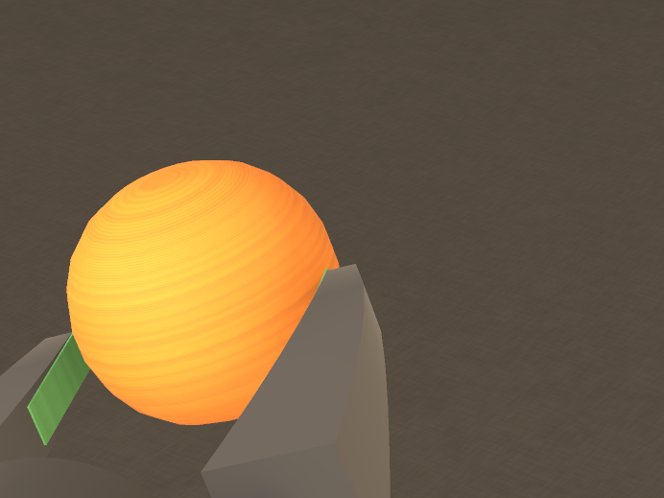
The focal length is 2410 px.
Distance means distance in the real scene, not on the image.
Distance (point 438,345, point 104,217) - 239.7 centimeters.
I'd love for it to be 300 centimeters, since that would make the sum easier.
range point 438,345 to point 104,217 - 239.7 centimeters.
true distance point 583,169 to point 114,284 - 292.1 centimeters.
